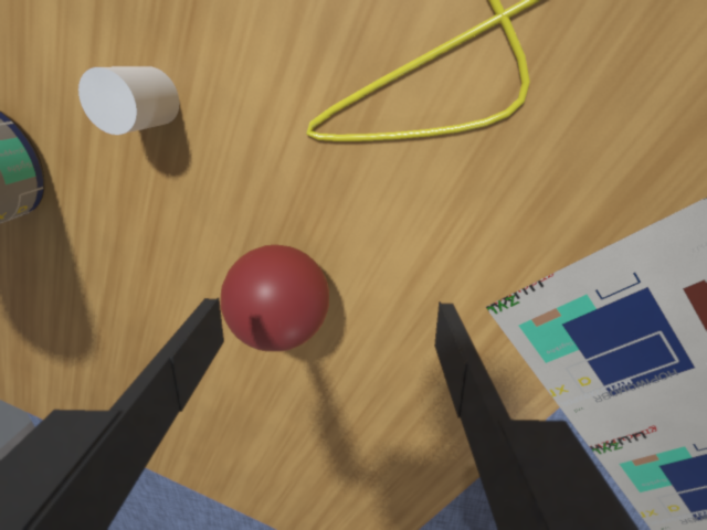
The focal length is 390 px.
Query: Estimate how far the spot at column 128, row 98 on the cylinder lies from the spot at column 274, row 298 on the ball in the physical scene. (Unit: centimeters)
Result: Approximately 10.2 centimetres
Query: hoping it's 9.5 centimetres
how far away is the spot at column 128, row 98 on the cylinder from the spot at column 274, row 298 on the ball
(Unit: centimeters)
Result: Approximately 10.2 centimetres
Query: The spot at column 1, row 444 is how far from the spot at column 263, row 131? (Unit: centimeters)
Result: Approximately 68.9 centimetres
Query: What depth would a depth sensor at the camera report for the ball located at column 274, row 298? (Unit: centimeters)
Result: Approximately 17.2 centimetres
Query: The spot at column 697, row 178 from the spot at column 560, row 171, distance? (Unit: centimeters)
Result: Approximately 5.4 centimetres
